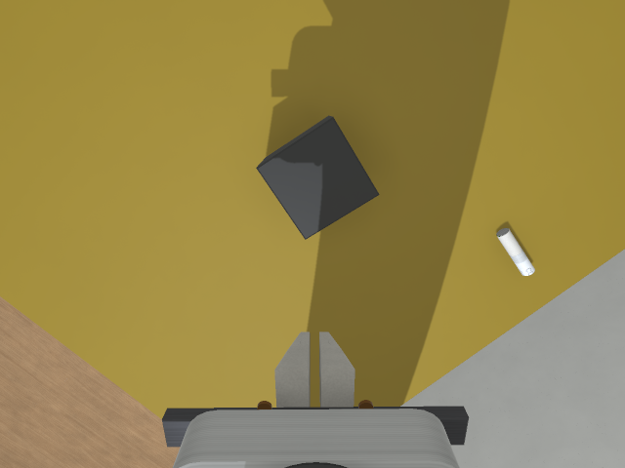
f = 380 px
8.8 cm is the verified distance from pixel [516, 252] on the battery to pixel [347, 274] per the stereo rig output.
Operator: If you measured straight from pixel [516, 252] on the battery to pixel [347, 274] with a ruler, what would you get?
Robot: 8.8 cm
